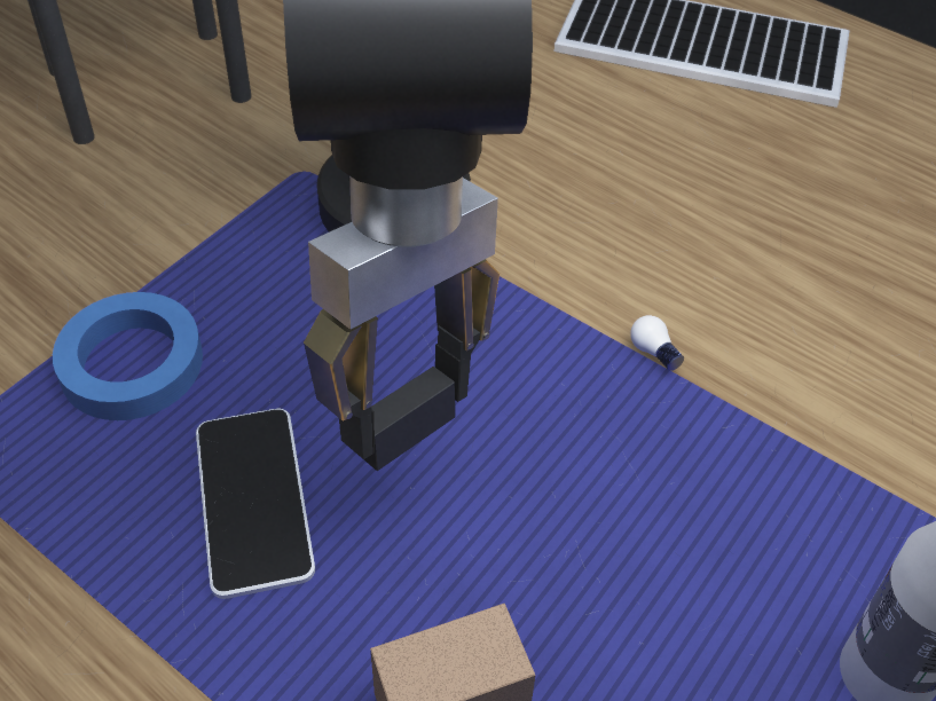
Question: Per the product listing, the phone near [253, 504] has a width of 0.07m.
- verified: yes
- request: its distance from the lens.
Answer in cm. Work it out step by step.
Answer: Real span = 7.0 cm (given)
Endpoints: (202, 511), (303, 495)
Span in pixels = sqrt((303 - 202)^2 + (511 - 495)^2) = 102 px
Focal length: about 1120 px
Distance from the camera = focal length * real span / span in pixels = 1120 * 7.0 / 102 = 76.9 cm
